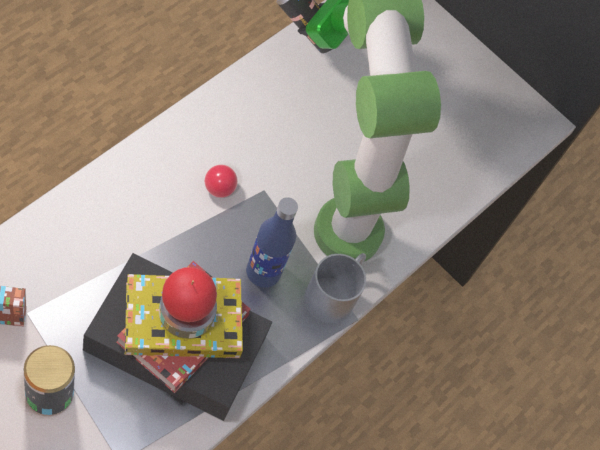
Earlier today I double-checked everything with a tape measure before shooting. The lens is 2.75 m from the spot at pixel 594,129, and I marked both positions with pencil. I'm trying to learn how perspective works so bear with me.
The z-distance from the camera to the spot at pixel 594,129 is 2.75 m.
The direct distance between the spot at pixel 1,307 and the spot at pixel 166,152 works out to 0.37 m.
